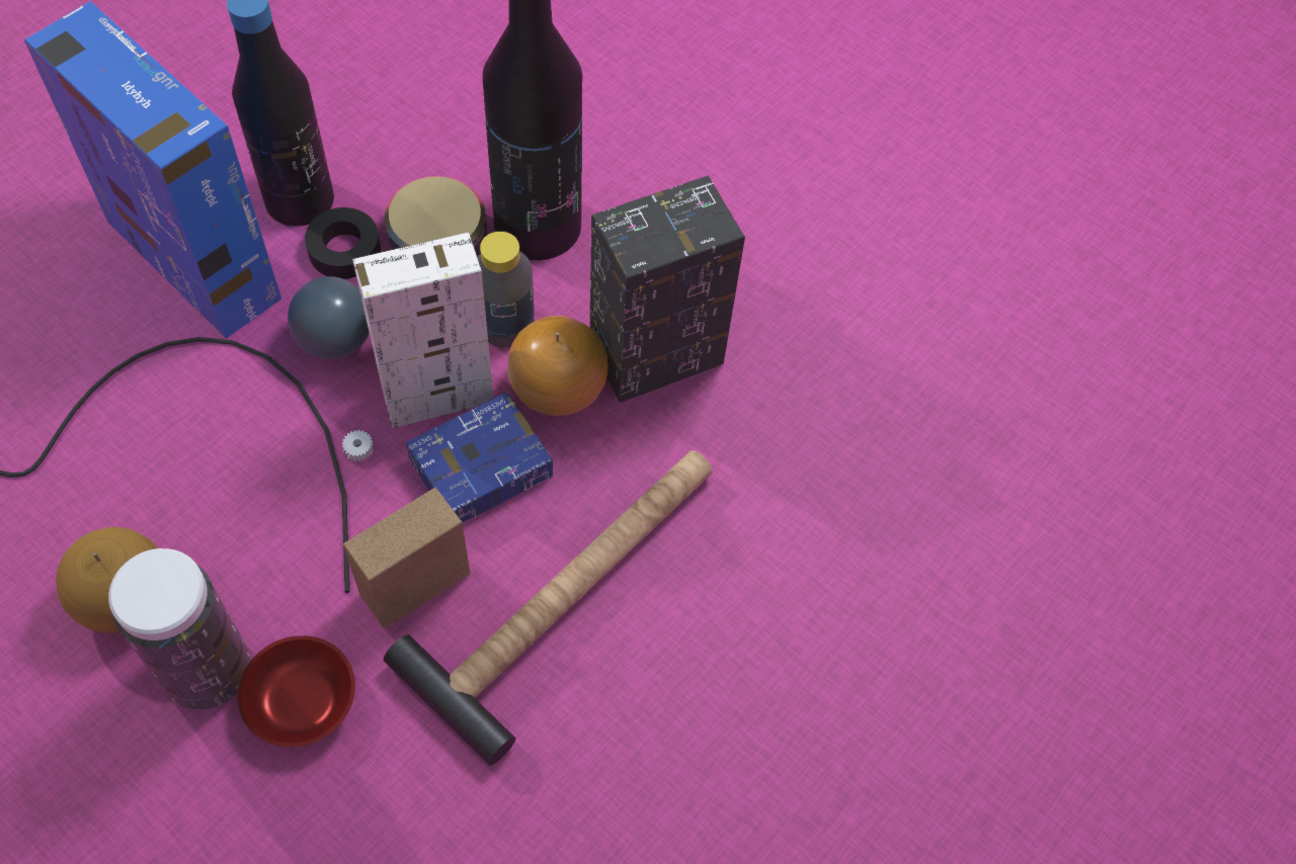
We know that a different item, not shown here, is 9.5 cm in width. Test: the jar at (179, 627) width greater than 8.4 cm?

no

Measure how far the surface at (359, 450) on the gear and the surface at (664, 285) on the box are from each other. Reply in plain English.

~27.9 cm

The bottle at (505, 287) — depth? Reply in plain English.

113.5 cm from the camera.

